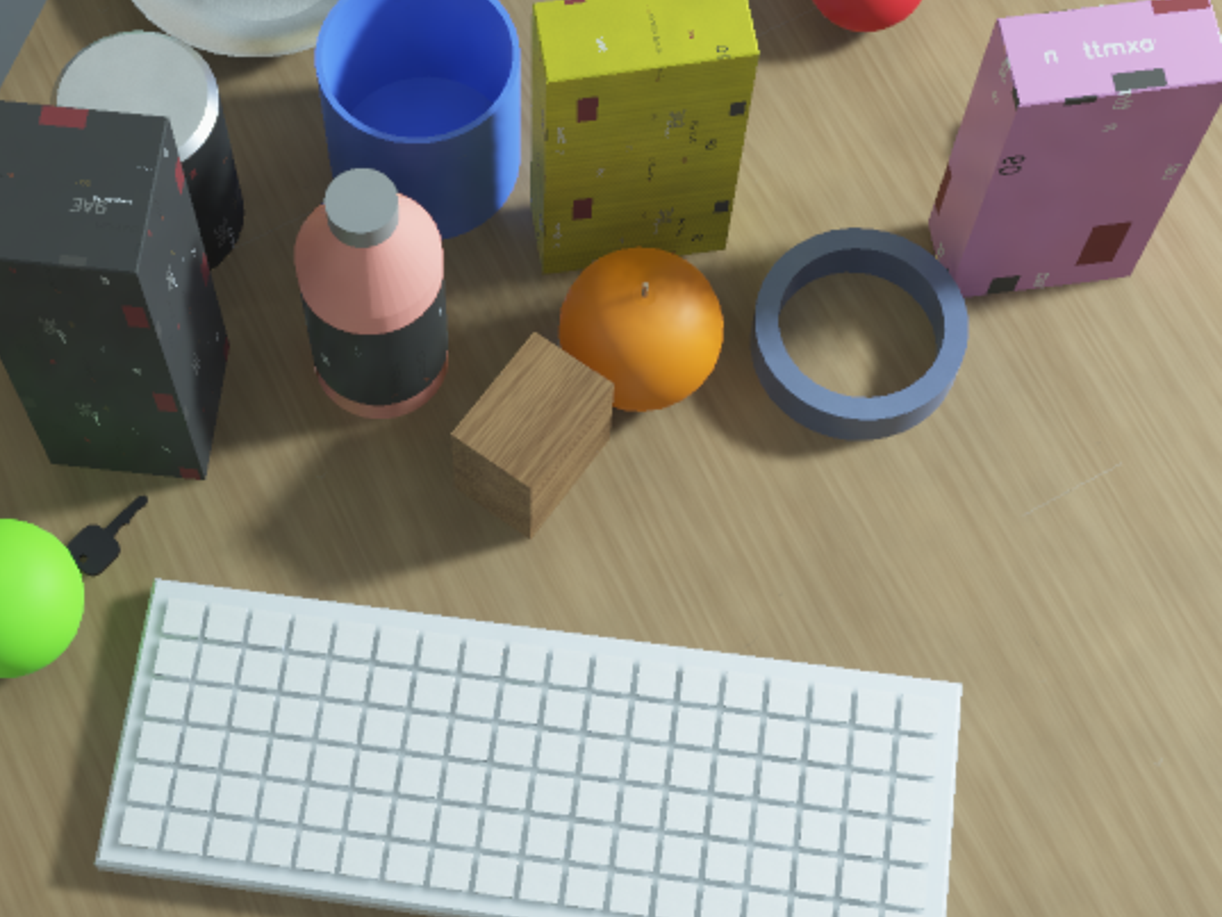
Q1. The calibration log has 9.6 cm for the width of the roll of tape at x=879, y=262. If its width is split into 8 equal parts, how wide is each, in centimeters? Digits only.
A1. 1.2

